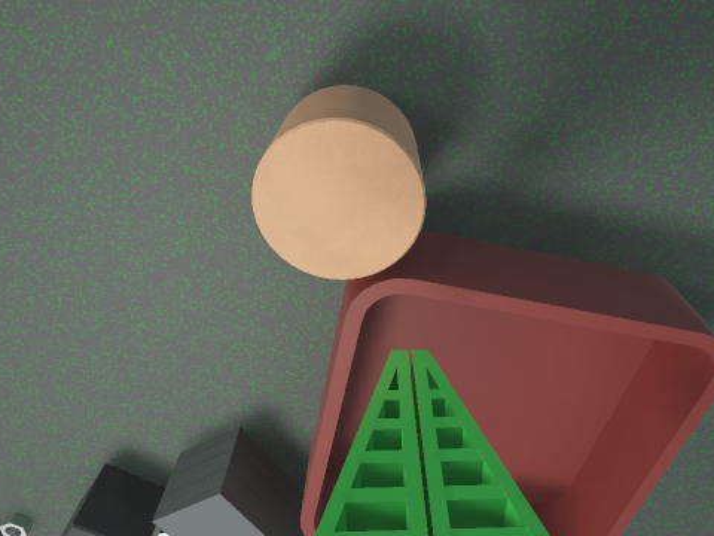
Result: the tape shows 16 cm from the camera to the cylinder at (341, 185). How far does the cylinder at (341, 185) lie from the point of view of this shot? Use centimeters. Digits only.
16
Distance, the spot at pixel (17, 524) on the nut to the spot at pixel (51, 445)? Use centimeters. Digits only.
6.4
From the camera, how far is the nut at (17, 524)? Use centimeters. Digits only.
31
